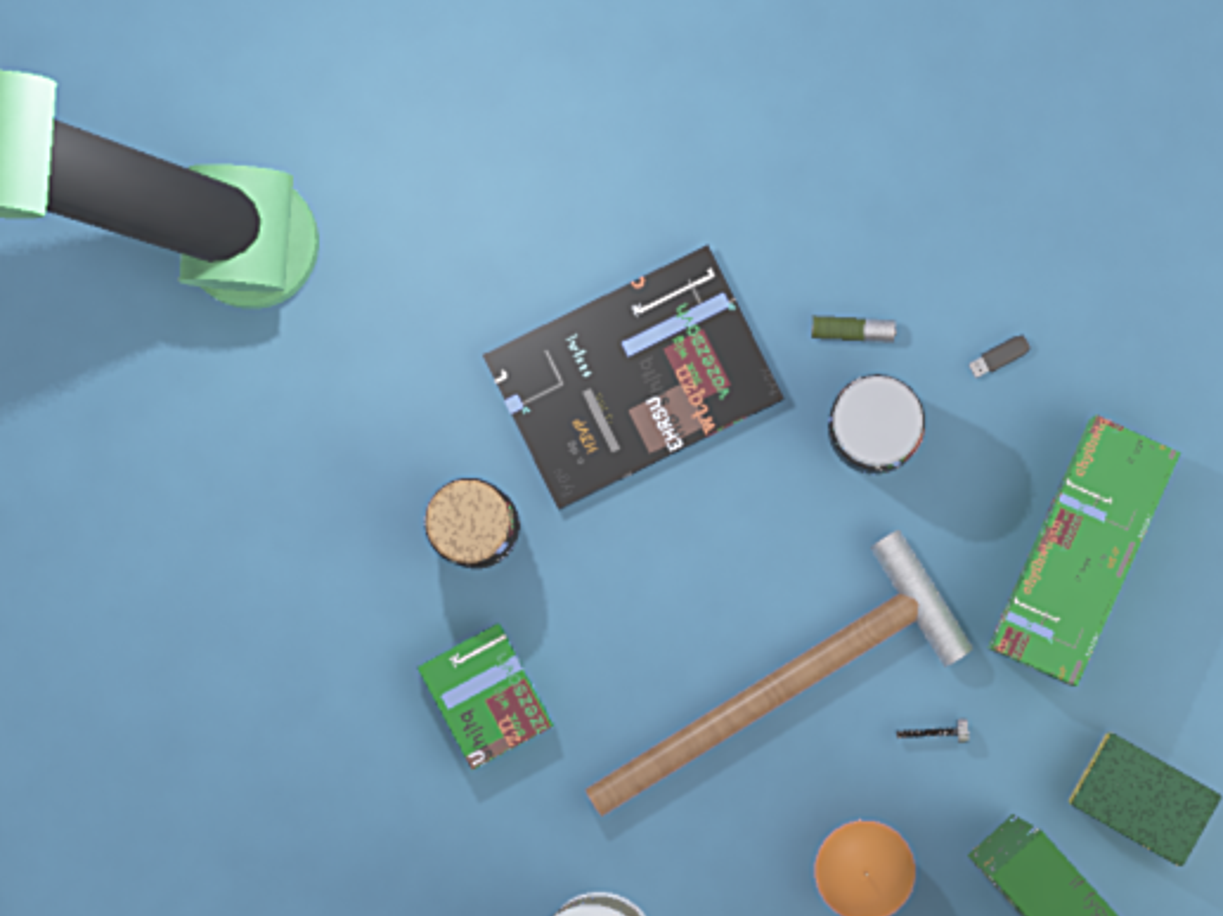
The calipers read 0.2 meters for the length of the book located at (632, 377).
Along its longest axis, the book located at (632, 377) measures 0.2 meters.
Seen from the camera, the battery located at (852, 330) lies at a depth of 3 meters.
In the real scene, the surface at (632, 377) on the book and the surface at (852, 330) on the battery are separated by 0.2 meters, point to point.
